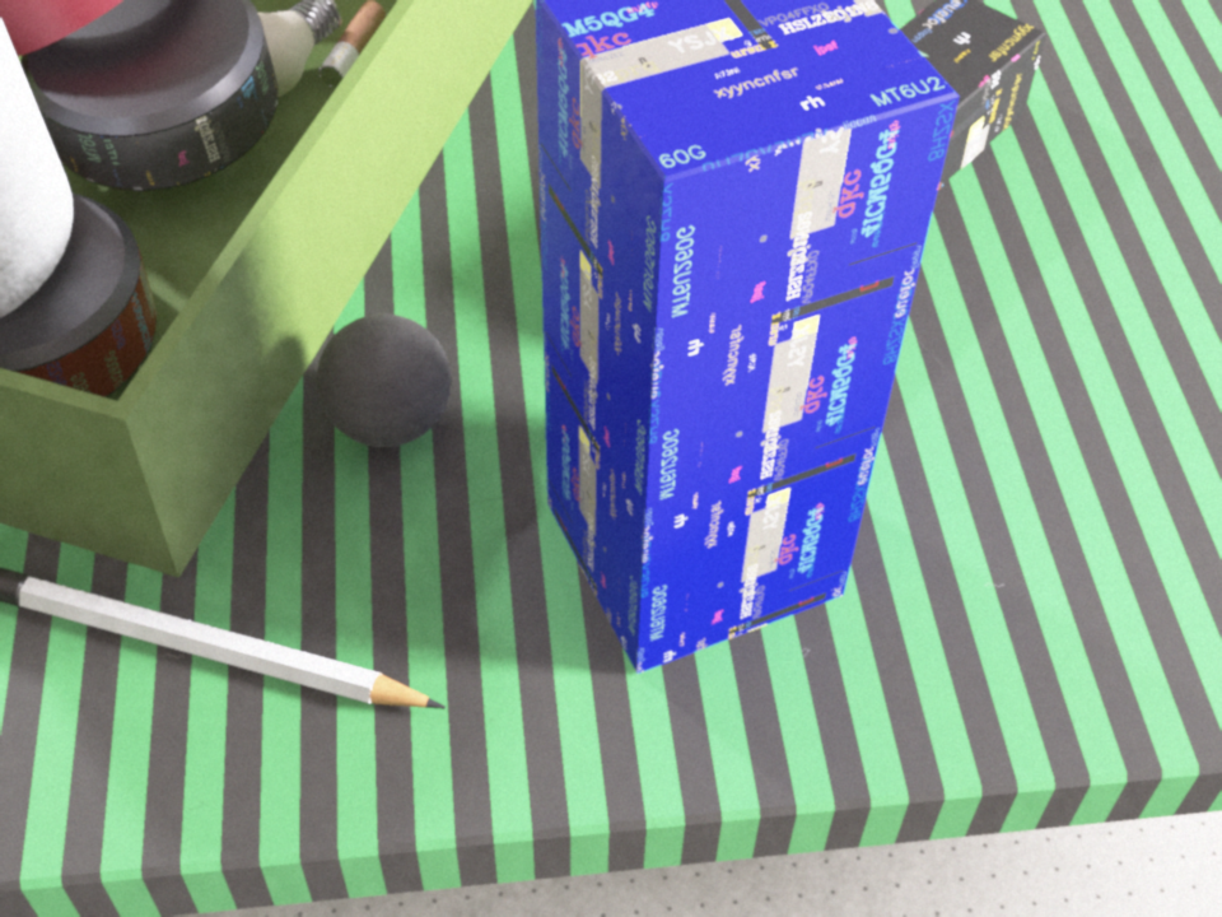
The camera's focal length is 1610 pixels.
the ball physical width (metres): 0.04
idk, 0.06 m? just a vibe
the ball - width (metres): 0.04
